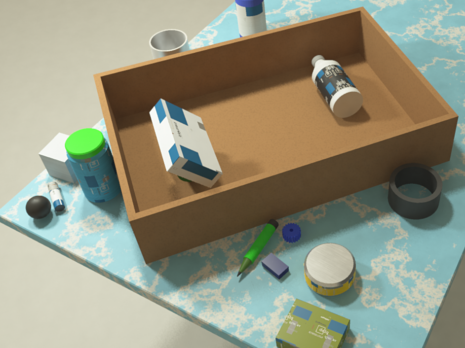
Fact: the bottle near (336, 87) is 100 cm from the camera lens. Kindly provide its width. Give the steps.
Depth = 100.0 cm (given)
Endpoints: (321, 93), (347, 76)
Apparent span = √((347 - 321)² + (93 - 76)²) = 31 px
Focal length ≈ 600 px
Actual span = depth · apparent span / focal length = 100.0 · 31 / 600 = 5.2 cm
